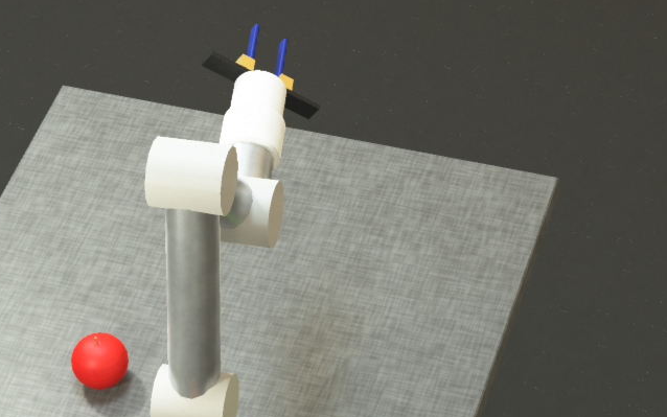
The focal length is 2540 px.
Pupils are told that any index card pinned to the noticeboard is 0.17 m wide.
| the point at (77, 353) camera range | 2.82 m |
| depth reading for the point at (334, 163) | 3.08 m |
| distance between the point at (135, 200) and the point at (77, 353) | 0.29 m |
